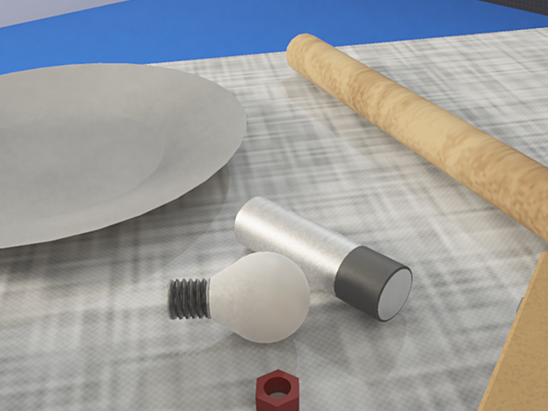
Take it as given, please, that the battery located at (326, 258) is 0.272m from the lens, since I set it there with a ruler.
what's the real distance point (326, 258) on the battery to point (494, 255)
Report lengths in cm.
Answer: 8.5
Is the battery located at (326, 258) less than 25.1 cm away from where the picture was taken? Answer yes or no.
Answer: no
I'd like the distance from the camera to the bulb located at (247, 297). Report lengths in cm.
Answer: 24.2
